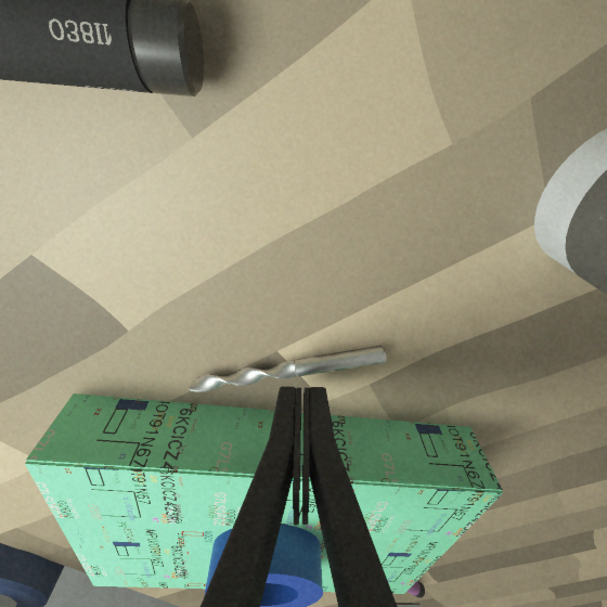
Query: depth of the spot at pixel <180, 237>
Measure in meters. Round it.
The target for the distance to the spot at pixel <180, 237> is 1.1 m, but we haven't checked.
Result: 0.11 m
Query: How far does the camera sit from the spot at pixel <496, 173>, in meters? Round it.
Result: 0.1 m
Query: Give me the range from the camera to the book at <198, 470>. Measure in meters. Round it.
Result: 0.13 m
